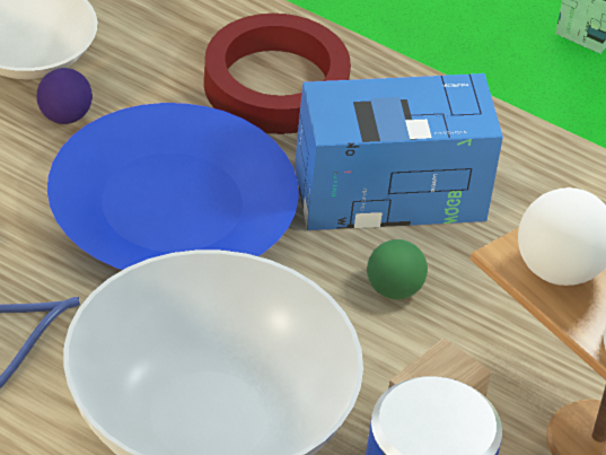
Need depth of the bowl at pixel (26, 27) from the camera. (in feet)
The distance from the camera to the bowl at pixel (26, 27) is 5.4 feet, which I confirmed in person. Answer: According to the information above, 5.4 feet.
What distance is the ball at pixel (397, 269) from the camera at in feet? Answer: 4.7 feet.
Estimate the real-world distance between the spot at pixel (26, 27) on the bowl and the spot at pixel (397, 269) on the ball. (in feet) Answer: Straight line: 1.2 feet.
